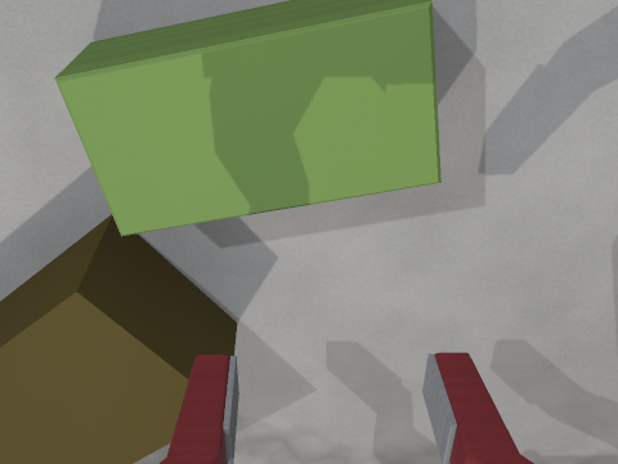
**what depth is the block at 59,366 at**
~136 mm

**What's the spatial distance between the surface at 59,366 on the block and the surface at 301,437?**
~99 mm

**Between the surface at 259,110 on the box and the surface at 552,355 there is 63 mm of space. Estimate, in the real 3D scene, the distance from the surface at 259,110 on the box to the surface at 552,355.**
63 mm

